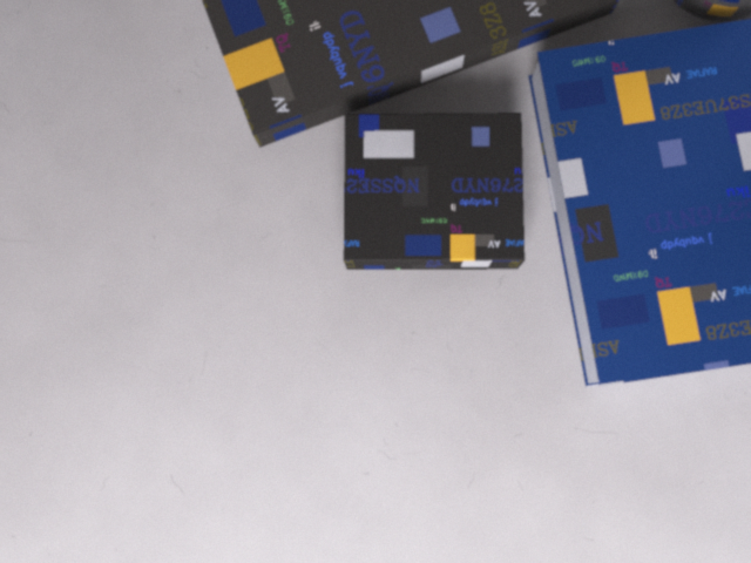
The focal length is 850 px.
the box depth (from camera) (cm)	42.5
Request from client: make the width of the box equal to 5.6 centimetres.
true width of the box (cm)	8.9
